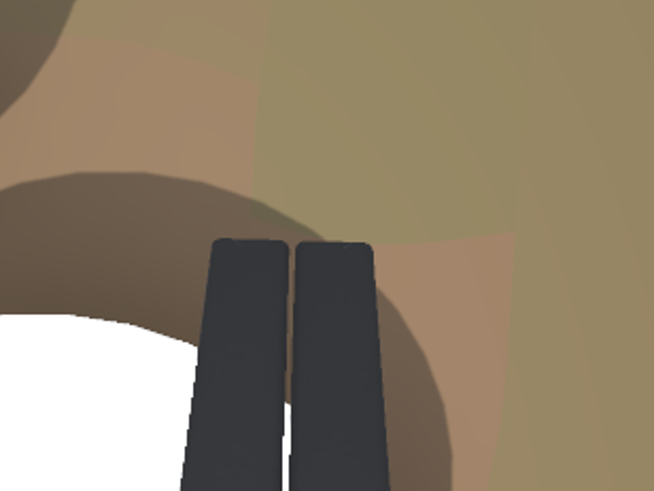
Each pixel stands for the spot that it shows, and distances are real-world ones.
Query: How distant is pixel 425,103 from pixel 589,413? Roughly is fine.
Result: About 8 cm
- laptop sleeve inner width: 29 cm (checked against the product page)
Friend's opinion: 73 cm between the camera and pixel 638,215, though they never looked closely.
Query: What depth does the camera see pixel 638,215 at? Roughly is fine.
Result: About 21 cm
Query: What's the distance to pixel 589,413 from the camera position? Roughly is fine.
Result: About 22 cm
